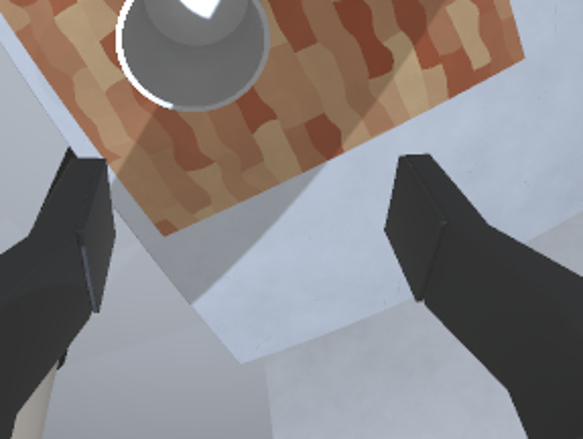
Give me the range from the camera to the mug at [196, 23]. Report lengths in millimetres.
348 millimetres
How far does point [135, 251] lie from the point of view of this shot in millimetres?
1490 millimetres
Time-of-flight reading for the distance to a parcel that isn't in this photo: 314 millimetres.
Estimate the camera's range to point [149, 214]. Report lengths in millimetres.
447 millimetres
